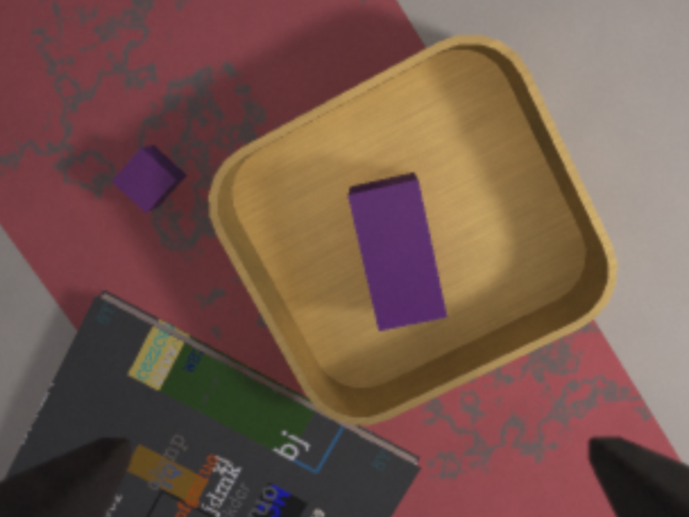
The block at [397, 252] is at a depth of 399 millimeters.
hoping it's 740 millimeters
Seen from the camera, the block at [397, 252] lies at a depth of 399 millimeters.
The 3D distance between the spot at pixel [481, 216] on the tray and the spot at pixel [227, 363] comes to 172 millimeters.
